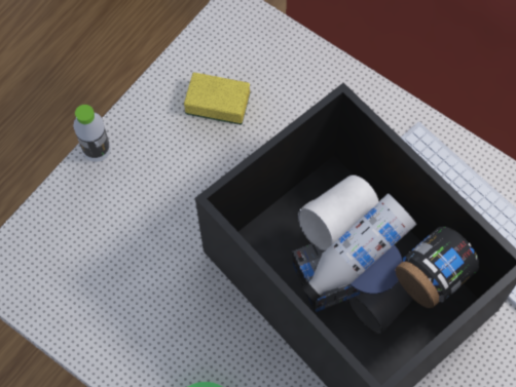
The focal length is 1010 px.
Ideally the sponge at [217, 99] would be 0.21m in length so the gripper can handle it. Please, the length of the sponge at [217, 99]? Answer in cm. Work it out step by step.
Depth ≈ 176.2 cm
Opposite edges: (187, 92), (246, 104)
Size in the image = √((246 − 187)² + (104 − 92)²) = 60 px
True size = depth × size in the image / focal length = 176.2 × 60 / 1010 = 10.5 cm
